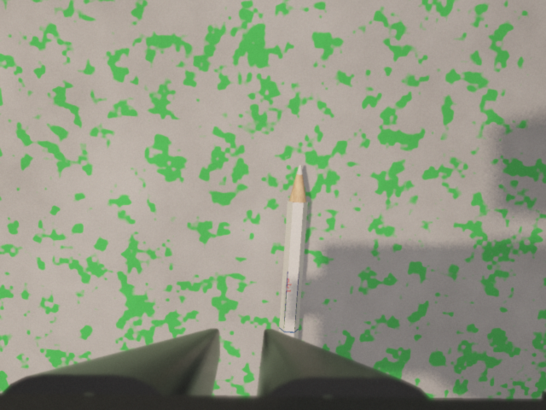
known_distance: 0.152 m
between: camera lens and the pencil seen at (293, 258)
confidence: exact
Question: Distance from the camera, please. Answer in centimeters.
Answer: 15.2

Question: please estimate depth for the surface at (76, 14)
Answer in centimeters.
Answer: 14.7

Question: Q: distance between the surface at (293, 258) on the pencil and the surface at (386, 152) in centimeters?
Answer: 5.5

